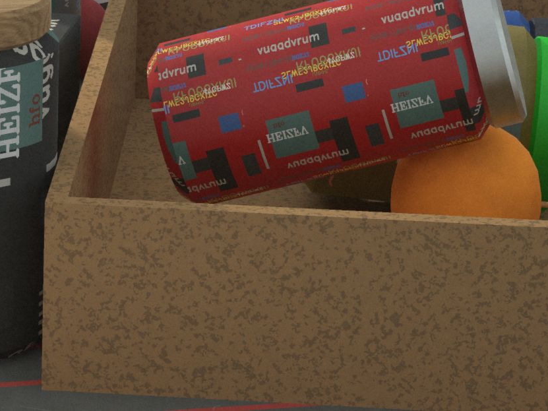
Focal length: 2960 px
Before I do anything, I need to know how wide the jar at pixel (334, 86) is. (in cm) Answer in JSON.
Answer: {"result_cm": 6.8}
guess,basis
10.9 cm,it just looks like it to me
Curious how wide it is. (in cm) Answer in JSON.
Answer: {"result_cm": 6.8}
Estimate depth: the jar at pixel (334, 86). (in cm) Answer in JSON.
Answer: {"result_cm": 116.7}
